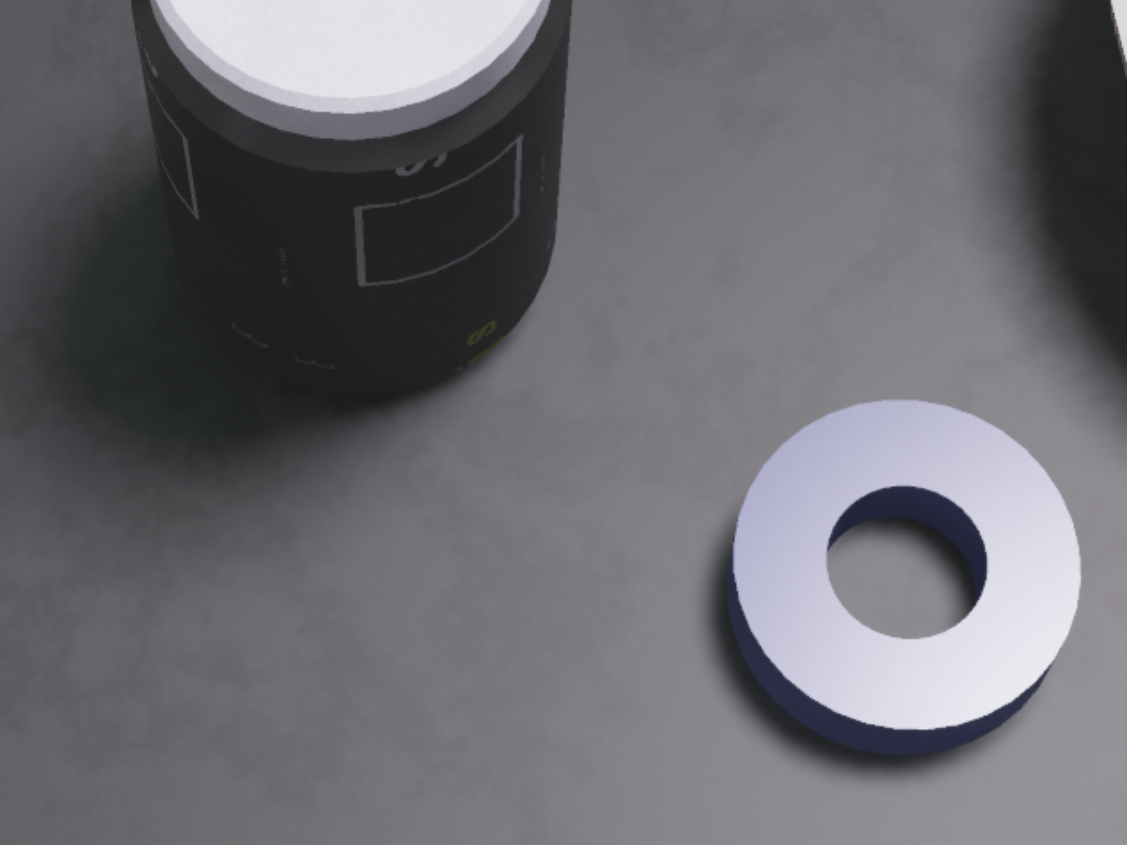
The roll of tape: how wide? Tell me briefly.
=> roughly 6.8 centimetres
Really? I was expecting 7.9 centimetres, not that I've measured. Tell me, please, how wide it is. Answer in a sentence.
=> That'd be about 6.8 centimetres.
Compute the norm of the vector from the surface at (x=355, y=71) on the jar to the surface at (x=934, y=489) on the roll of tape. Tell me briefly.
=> 16.7 centimetres or so.
